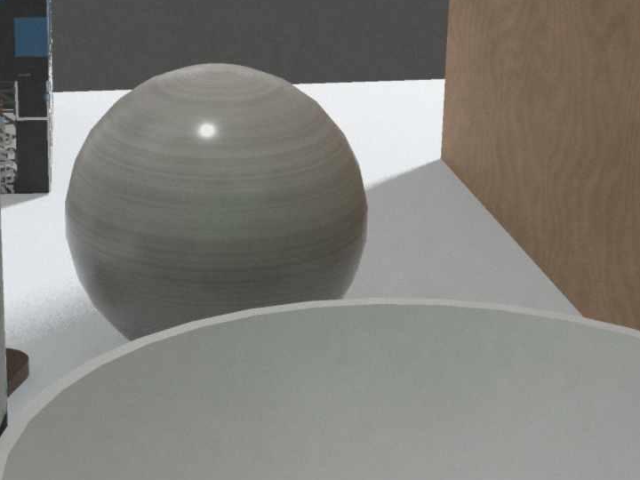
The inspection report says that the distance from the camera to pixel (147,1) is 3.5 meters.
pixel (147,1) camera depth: 3.5 meters
